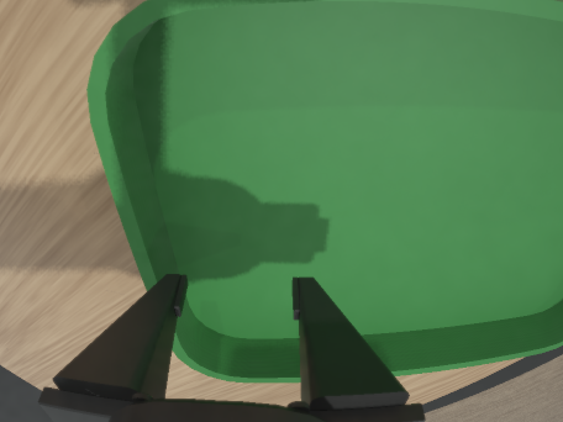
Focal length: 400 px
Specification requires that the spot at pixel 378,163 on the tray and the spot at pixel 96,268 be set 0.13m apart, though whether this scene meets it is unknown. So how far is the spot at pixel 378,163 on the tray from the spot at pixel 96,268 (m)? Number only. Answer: 0.139
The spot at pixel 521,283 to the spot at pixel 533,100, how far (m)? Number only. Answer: 0.105
